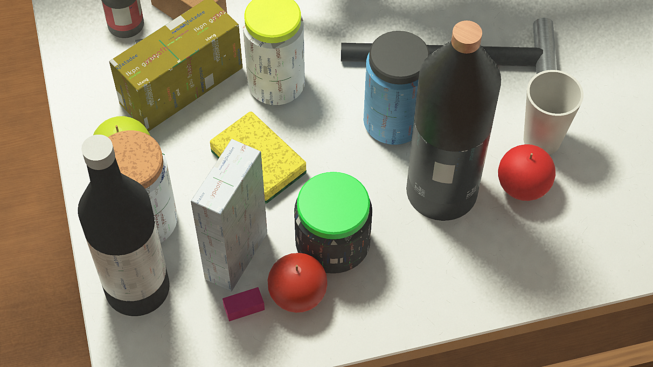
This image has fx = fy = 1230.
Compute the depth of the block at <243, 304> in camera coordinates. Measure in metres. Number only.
1.41
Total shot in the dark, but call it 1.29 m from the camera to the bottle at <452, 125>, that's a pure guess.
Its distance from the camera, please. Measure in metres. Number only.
1.32
